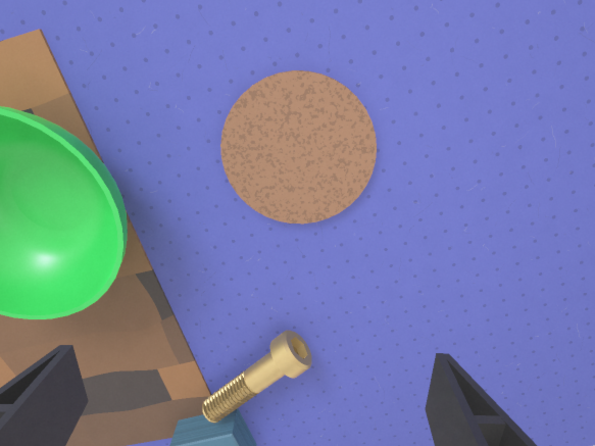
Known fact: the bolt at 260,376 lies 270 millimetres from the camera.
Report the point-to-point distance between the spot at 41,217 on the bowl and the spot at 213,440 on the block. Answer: 186 millimetres
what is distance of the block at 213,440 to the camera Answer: 292 millimetres
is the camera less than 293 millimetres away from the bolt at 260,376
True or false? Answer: true
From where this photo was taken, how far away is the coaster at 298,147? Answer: 227 millimetres
